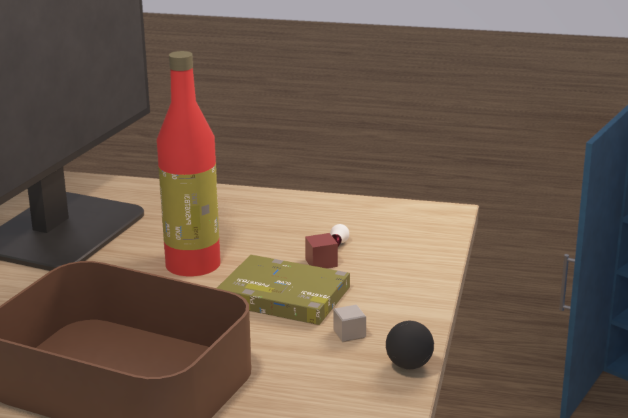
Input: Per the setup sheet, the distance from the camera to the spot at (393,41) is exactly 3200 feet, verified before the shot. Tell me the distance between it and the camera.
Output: Roughly 19 feet. The 3200 feet figure must have the wrong number or unit.
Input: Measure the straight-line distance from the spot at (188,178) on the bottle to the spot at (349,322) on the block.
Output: 1 foot
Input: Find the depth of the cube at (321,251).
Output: Approximately 5.2 feet.
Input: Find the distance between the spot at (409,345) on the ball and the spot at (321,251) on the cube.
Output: My estimate is 0.9 feet.
